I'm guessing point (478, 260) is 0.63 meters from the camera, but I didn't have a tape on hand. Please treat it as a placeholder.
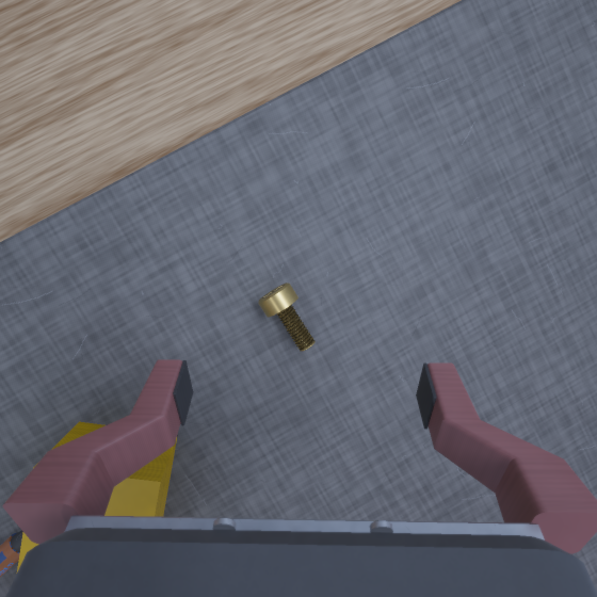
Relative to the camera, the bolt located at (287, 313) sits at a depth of 0.265 meters.
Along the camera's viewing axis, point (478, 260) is 0.295 meters out.
